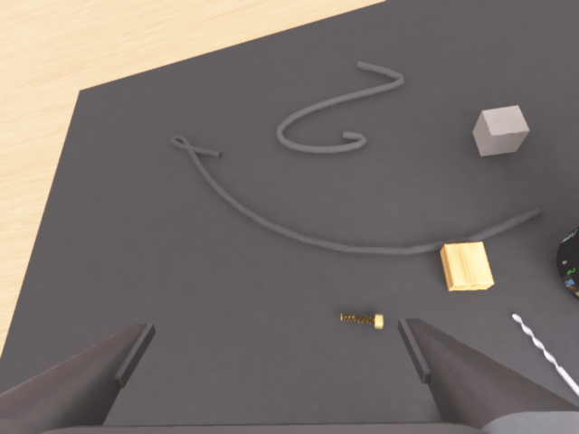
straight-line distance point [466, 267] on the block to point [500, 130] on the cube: 11 centimetres
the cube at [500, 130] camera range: 23 centimetres
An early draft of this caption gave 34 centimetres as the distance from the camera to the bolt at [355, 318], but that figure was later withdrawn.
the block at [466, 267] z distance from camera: 20 centimetres
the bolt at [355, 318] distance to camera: 21 centimetres
